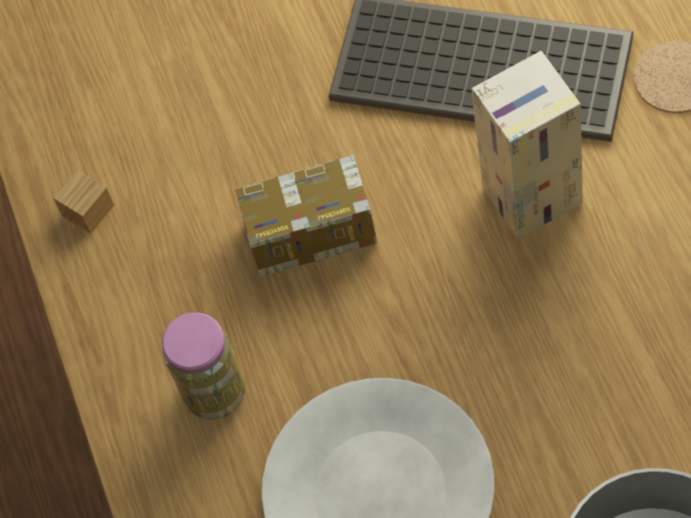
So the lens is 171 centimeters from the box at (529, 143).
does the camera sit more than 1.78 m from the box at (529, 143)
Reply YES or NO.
NO.
